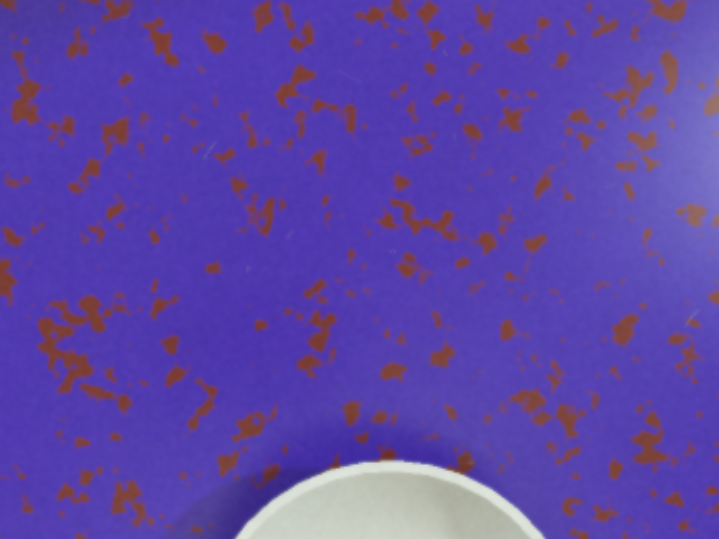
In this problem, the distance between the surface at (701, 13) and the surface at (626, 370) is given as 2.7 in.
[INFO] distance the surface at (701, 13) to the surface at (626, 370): 2.7 in
